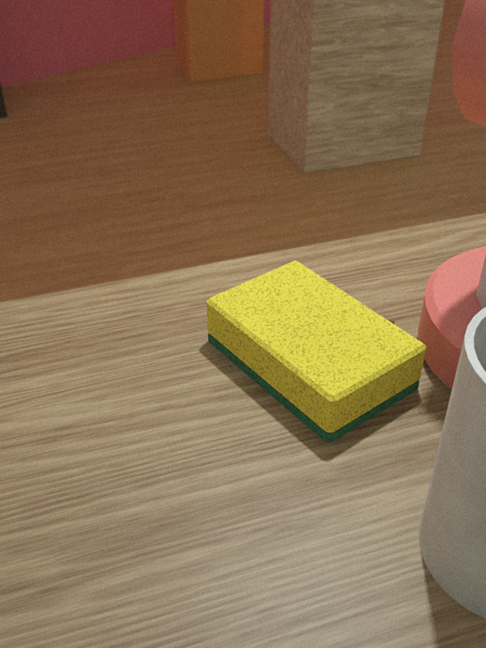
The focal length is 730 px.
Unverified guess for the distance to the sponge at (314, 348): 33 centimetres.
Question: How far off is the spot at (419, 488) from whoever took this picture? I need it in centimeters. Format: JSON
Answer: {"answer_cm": 33.7}

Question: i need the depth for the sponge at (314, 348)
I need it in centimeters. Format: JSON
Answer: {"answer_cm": 36.9}

